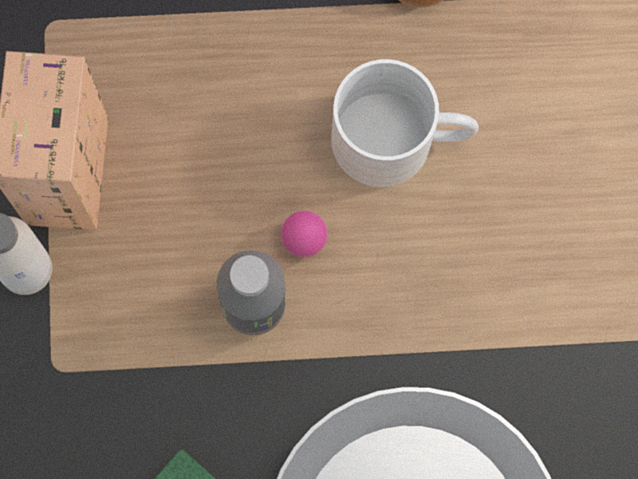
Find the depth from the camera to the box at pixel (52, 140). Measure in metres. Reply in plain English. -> Somewhere near 1.2 meters.
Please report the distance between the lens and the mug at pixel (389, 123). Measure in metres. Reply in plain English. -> Depth: 1.37 meters.
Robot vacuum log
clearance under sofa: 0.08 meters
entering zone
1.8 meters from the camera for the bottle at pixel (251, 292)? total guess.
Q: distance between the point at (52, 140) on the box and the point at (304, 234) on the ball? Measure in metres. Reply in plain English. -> Around 0.23 meters, point to point.
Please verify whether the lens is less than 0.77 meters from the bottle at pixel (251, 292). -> No
